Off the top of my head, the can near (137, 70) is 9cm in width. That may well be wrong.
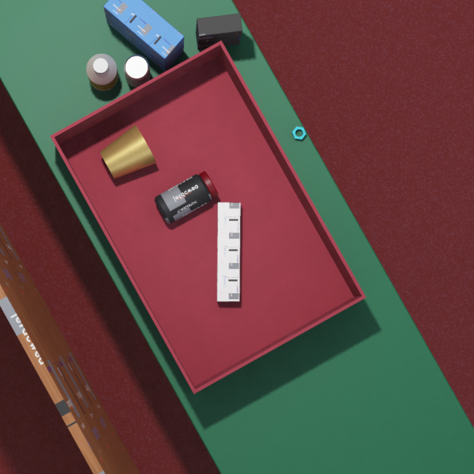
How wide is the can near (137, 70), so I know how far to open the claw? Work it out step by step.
Distance from the camera ~ 384.6 cm
Opposite edges: (125, 72), (149, 68)
Span in the image = sqrt((149 - 125)**2 + (72 - 68)**2) = 24 px
Focal length ~ 1870 px
Actual span = distance from the camera * span in the image / focal length = 384.6 * 24 / 1870 = 4.9 cm
